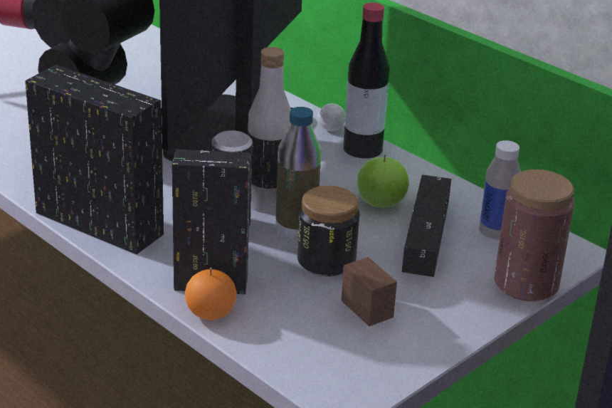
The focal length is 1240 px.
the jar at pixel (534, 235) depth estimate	1.49m
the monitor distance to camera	1.72m
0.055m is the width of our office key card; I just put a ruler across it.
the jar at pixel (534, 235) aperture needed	0.08m
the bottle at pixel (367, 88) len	0.24m
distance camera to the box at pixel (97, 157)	1.57m
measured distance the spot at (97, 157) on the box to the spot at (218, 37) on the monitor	0.27m
